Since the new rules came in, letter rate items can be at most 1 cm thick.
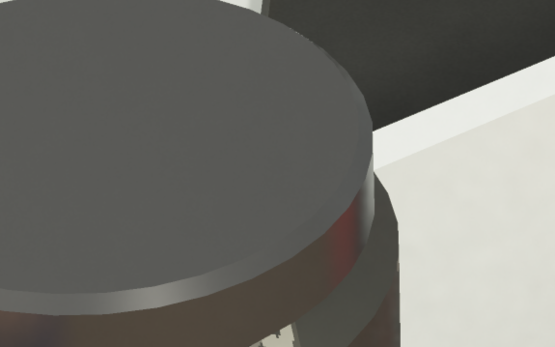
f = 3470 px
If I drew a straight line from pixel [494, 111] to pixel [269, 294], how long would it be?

About 15.5 cm, straight-line.

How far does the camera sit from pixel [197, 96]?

It's about 49.5 cm away.

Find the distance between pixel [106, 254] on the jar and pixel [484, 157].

About 16.3 cm apart.

